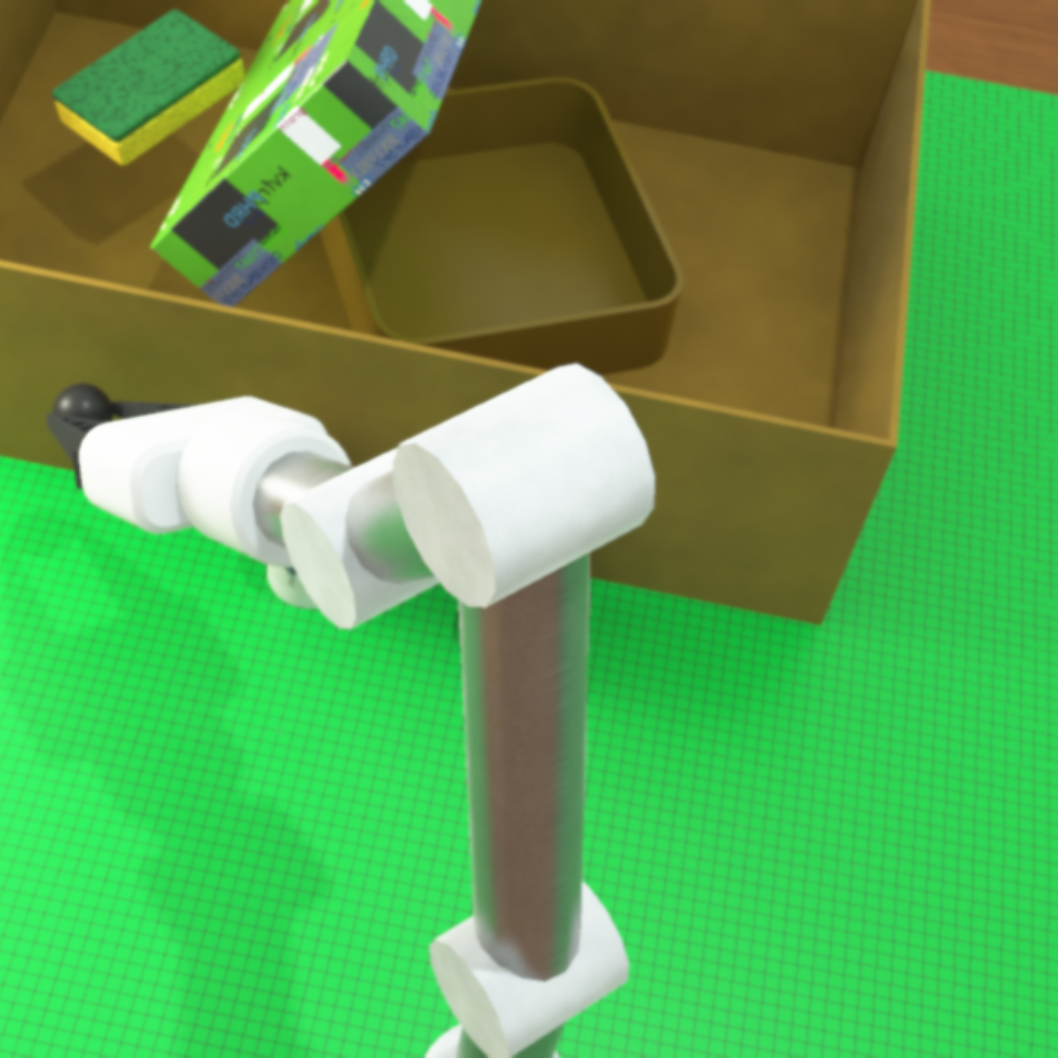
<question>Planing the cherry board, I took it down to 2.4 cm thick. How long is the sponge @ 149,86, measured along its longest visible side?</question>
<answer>I'd say 10.6 cm.</answer>
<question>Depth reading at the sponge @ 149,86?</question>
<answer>Close to 118.5 cm.</answer>
